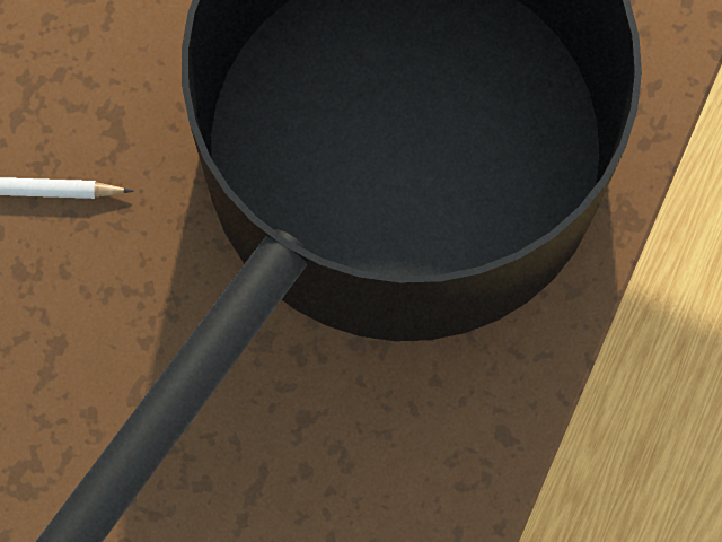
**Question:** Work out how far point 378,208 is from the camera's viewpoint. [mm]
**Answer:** about 1030 millimetres

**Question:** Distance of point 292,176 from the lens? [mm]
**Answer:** about 1034 millimetres

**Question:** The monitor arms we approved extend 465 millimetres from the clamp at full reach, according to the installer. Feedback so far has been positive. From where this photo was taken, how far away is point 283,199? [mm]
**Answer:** about 1031 millimetres

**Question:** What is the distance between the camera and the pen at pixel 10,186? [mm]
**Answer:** about 1028 millimetres

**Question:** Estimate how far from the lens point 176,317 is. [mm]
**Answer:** about 1019 millimetres

